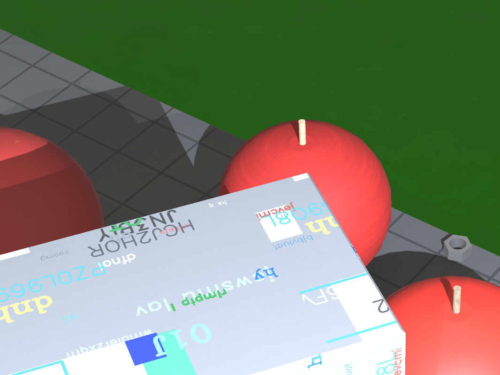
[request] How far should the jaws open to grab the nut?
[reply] 1.1 centimetres
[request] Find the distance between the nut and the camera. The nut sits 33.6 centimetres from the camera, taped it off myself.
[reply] 33.6 centimetres
